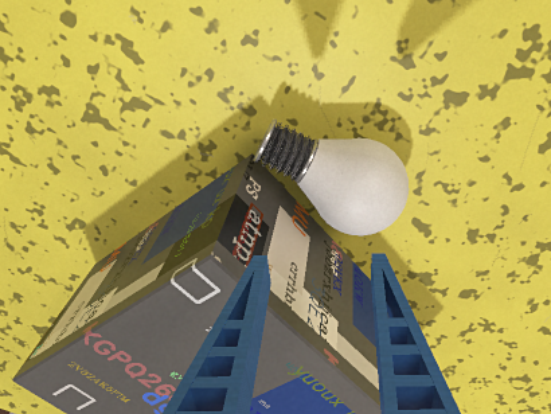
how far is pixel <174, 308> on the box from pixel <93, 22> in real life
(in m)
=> Approximately 0.1 m.
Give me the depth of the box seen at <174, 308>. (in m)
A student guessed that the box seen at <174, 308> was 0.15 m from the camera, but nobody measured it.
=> Approximately 0.14 m.
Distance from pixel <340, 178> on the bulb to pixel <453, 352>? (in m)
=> Approximately 0.13 m.
